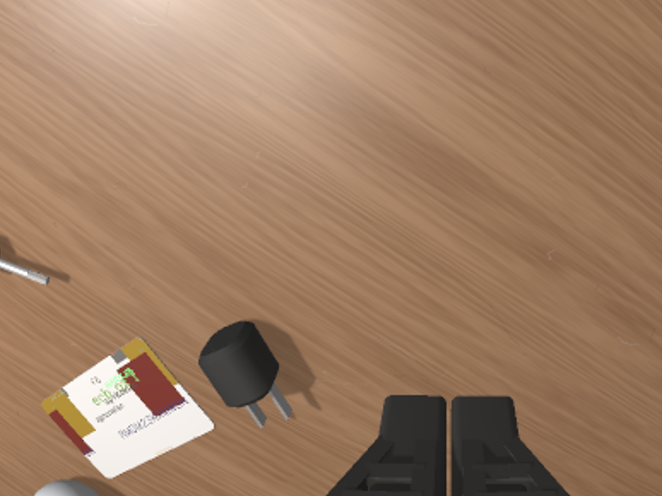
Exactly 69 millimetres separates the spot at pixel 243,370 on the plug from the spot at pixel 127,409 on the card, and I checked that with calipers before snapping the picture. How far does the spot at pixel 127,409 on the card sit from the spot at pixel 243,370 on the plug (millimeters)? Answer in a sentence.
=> The vector from the spot at pixel 243,370 on the plug to the spot at pixel 127,409 on the card has a length of 69 millimetres.
